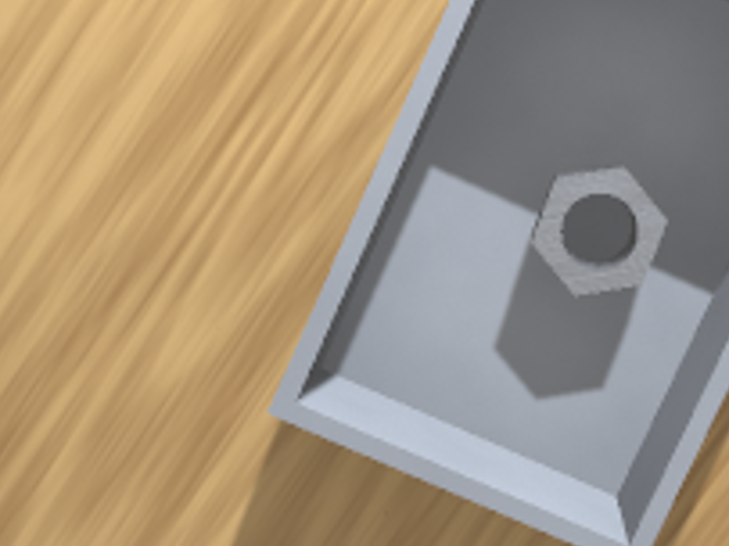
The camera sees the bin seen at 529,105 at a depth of 40.7 cm.
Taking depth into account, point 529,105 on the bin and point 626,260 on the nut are 6.2 cm apart.
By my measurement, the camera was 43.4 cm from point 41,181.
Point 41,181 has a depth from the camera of 43.4 cm.
